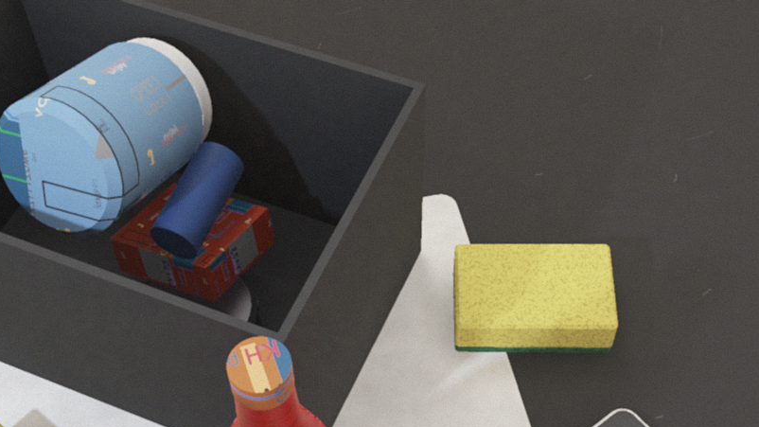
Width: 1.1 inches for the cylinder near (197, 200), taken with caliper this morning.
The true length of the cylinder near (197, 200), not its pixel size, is 2.6 inches.
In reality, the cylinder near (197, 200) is 1.1 inches wide.
